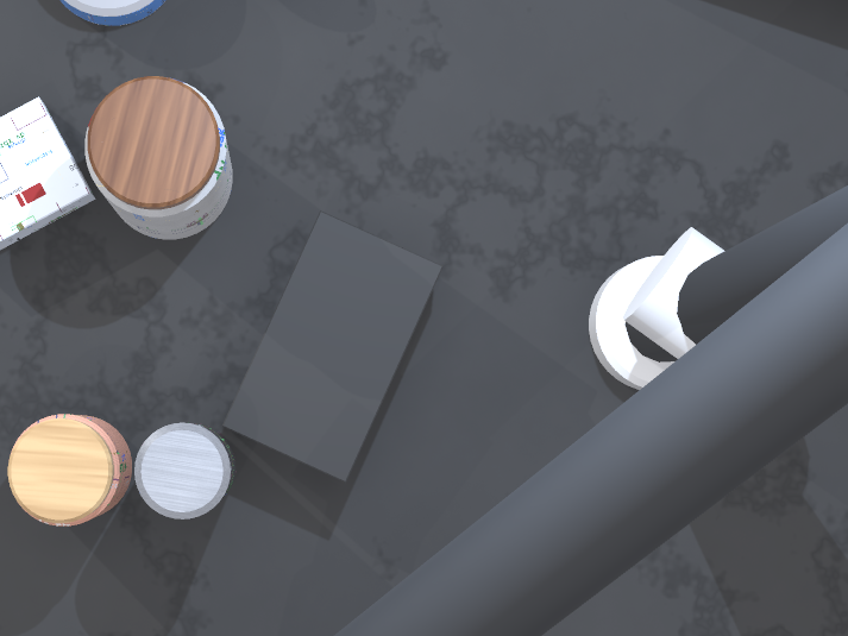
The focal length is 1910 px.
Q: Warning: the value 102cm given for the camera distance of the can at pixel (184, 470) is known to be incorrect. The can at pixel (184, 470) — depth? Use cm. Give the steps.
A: Actual size ~ 5.5 cm
Edges: (148, 504), (219, 433)
Size in the image = sqrt((219 - 148)**2 + (504 - 433)**2) = 100 px
Distance from the camera = focal length * actual size / size in the image = 1910 * 5.5 / 100 = 105.0 cm
